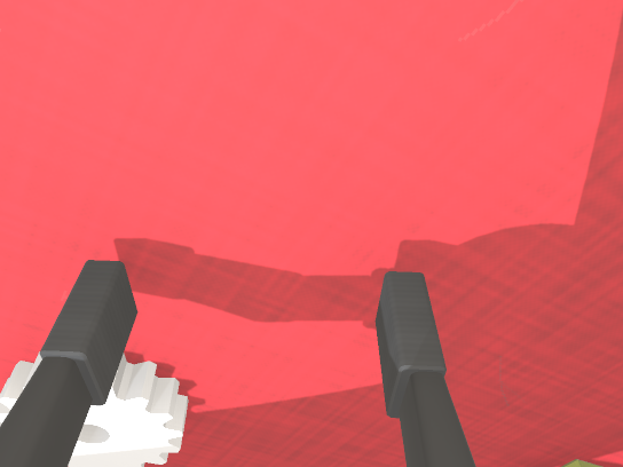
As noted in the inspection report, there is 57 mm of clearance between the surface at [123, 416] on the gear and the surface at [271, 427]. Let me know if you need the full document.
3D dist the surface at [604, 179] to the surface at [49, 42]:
122 mm.
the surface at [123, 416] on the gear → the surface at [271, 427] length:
57 mm.
